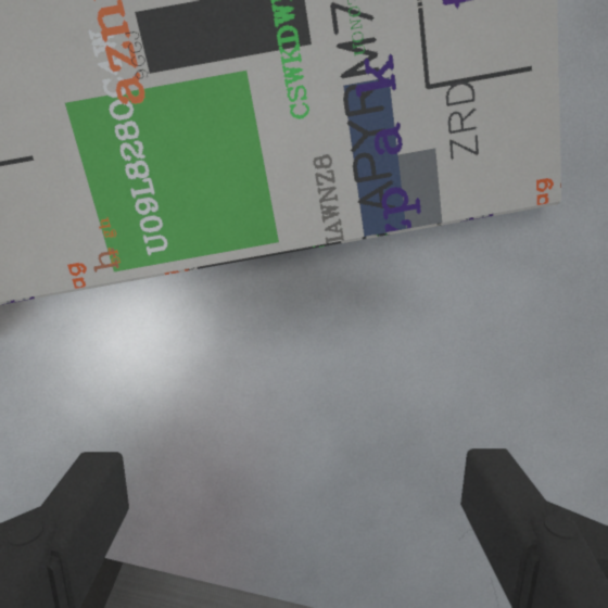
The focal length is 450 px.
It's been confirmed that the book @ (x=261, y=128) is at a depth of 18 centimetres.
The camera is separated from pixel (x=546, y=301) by 21.9 centimetres.
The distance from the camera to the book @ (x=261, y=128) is 18 centimetres.
